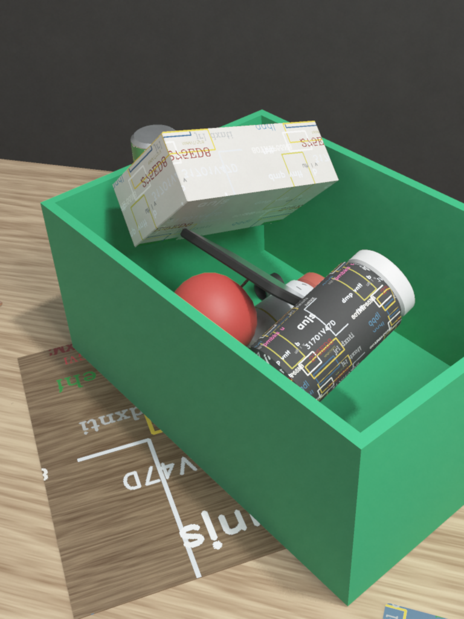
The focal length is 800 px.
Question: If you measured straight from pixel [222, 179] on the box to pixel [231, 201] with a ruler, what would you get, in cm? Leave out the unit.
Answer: 2.5

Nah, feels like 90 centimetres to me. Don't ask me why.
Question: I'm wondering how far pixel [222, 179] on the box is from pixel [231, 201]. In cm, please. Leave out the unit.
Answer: 2.5

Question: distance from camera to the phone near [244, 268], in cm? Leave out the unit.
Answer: 62.7

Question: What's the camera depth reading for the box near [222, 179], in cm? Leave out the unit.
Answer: 65.9

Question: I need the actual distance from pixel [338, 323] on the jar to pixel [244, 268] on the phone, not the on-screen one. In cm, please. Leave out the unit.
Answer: 9.7

